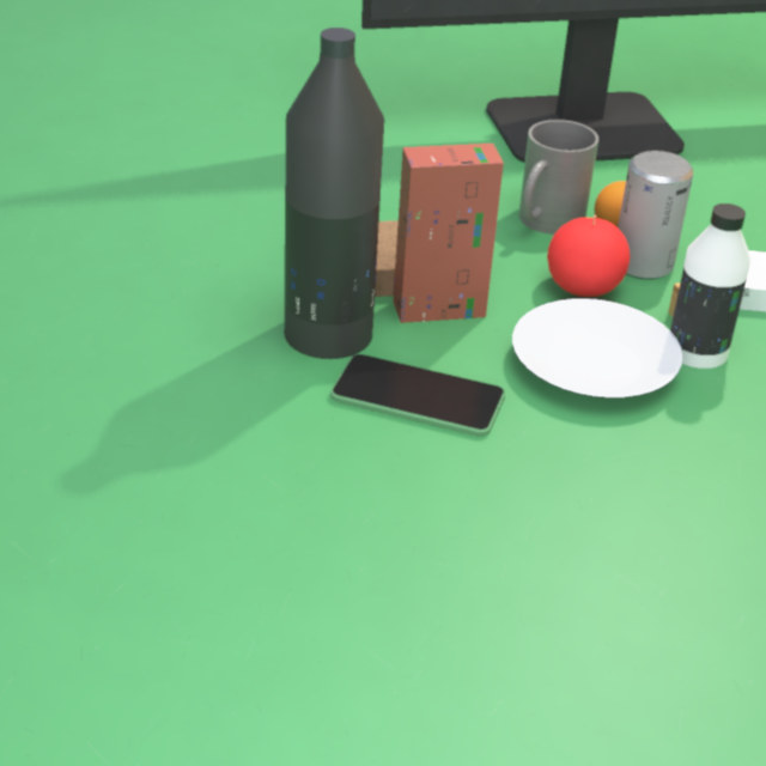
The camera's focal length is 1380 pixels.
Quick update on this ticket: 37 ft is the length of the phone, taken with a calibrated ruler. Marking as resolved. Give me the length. Roughly 0.5 ft. The 37 ft figure must have the wrong number or unit.
